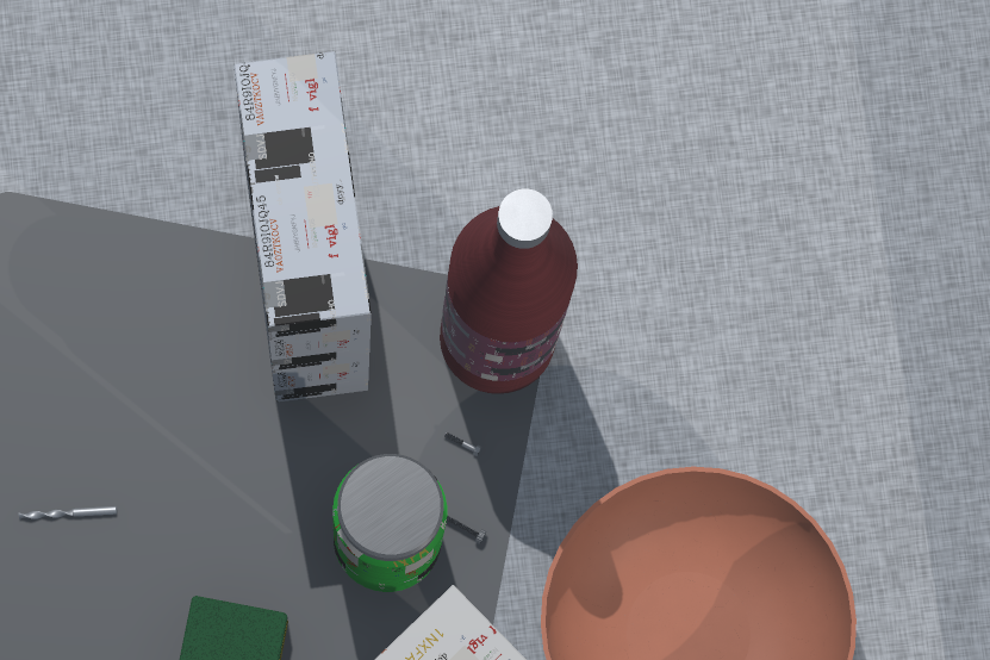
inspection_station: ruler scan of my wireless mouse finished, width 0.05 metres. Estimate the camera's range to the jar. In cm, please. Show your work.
True size: about 6.7 cm
Edges: (334, 522), (444, 522)
Size in pixels = 444 - 334 = 110 px
Focal length: about 2990 px
Depth = focal length * true size / size in pixels = 2990 * 6.7 / 110 = 182.1 cm
